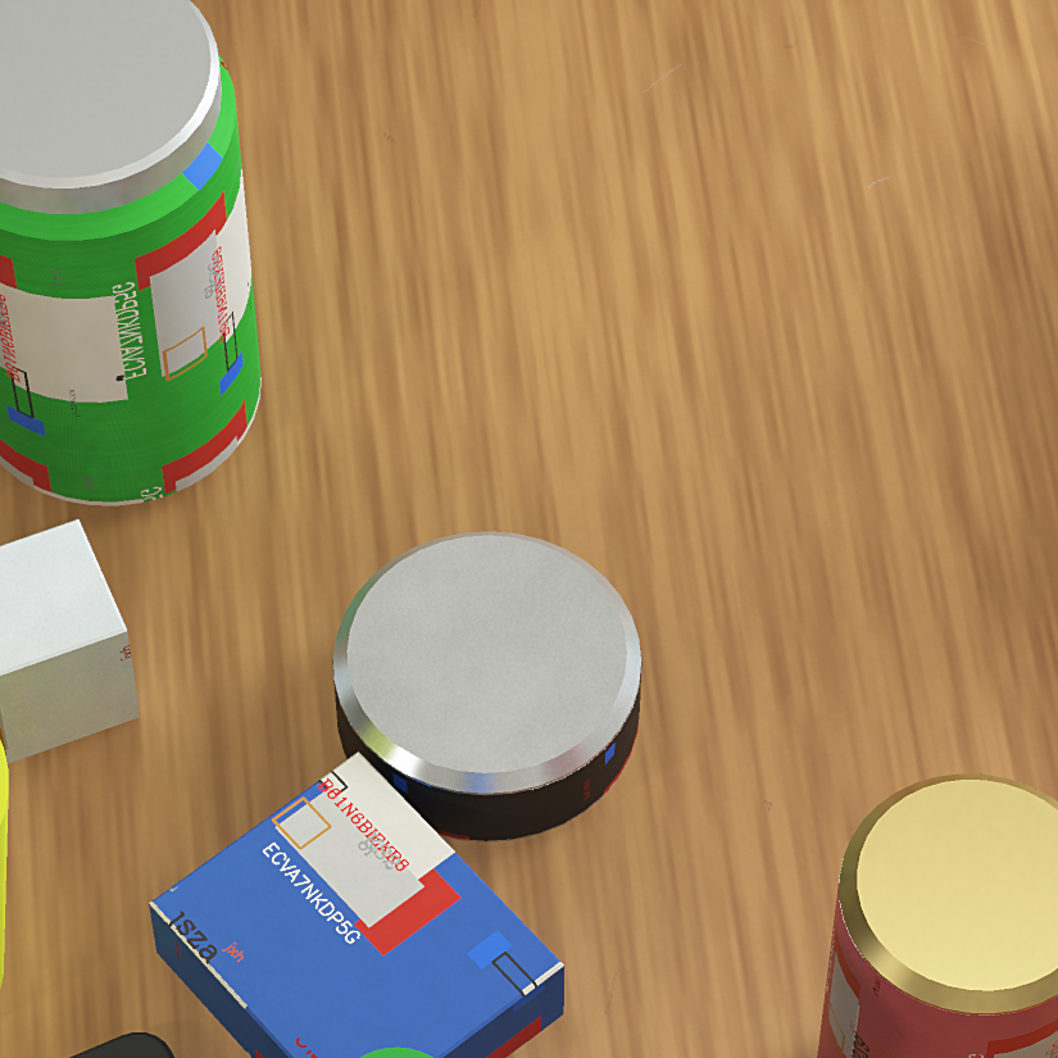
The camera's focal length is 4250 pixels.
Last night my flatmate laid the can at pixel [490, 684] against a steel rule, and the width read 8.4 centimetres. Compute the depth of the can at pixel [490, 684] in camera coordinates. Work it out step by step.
True size ≈ 8.4 cm, as given
Edges: (335, 686), (640, 686)
Size in pixels = 640 − 335 = 305 px
Distance = focal length × true size / size in pixels = 4250 × 8.4 / 305 = 117.0 cm
